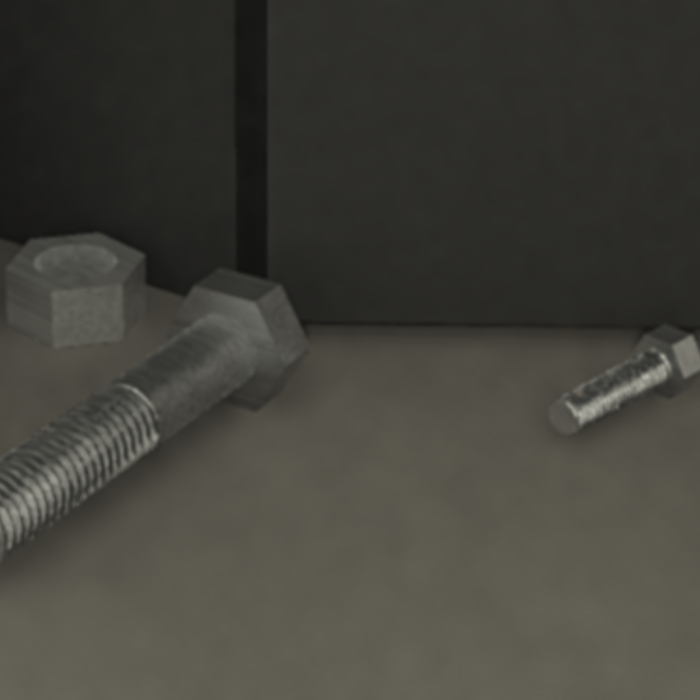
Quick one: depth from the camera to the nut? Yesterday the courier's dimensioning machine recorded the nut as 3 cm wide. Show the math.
True size = 3.0 cm (from the question)
Edge pixels: (6, 291), (145, 291)
Size in the image = 145 - 6 = 139 px
Focal length ≈ 3400 px
Depth = focal length · true size / size in the image = 3400 · 3.0 / 139 = 73.4 cm
